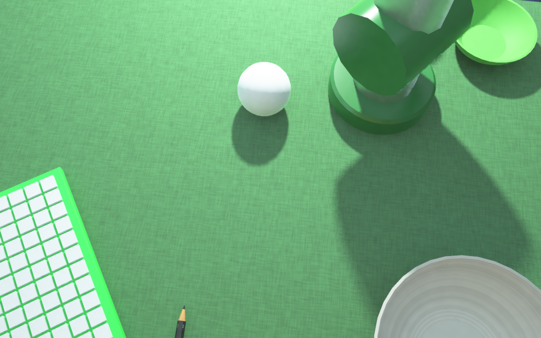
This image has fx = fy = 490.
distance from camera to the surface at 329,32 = 69.4cm
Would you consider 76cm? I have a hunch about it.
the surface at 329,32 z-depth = 69.4cm
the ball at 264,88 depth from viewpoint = 58.2cm
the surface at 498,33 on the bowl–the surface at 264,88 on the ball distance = 35.7cm
